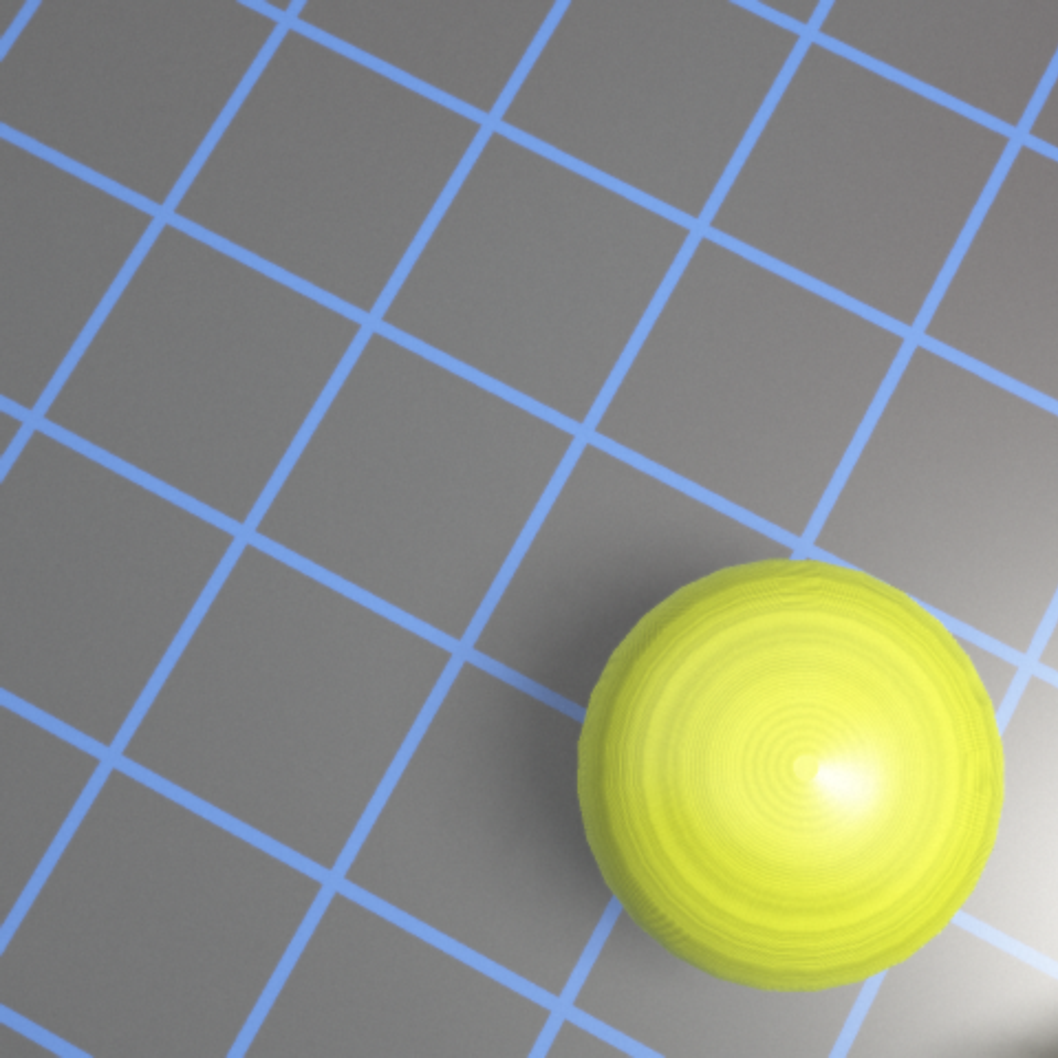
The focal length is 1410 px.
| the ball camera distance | 20.4 cm |
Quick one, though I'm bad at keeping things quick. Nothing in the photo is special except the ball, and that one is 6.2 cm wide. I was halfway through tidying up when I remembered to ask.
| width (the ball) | 6.2 cm |
